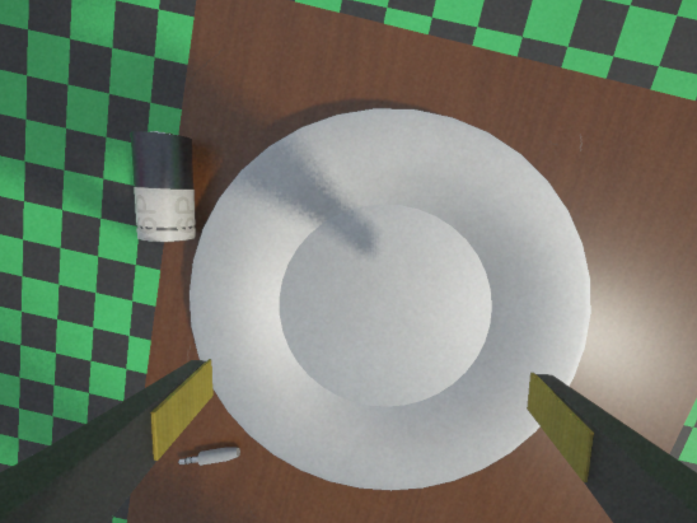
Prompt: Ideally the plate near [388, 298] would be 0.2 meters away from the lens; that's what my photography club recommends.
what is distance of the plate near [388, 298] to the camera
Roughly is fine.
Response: 0.19 meters.

